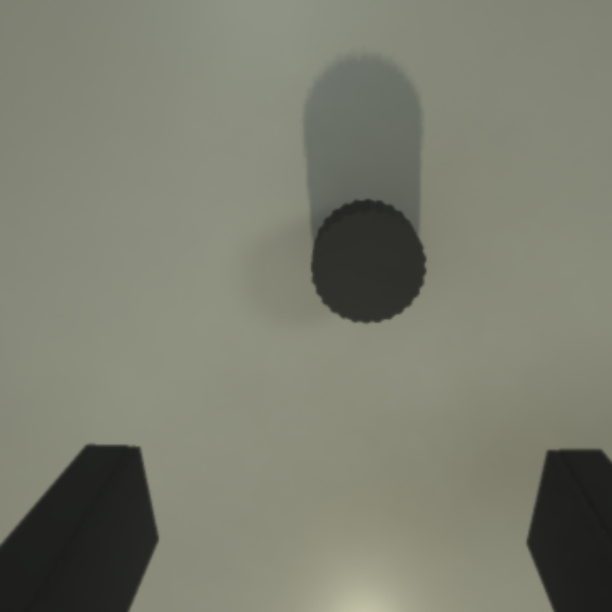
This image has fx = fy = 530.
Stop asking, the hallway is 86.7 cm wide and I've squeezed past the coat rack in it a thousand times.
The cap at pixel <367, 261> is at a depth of 16.2 cm.
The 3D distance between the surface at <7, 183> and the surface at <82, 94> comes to 3.8 cm.
